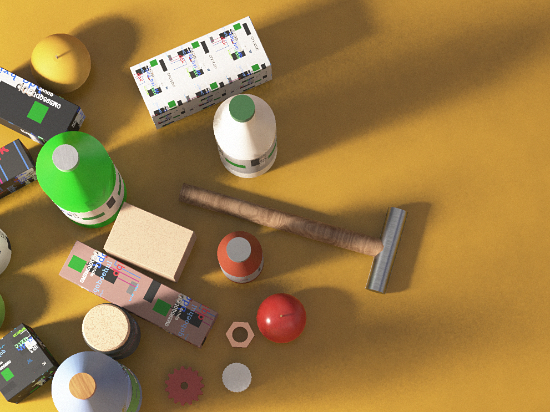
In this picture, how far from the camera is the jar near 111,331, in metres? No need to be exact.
2.4 m.

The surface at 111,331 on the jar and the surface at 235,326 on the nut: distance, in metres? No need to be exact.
Roughly 0.2 m.

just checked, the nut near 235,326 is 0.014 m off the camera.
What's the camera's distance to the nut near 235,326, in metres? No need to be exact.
About 2.5 m, going by the photo. Is 0.014 m a typo?

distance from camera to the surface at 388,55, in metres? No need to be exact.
It's 2.6 m away.

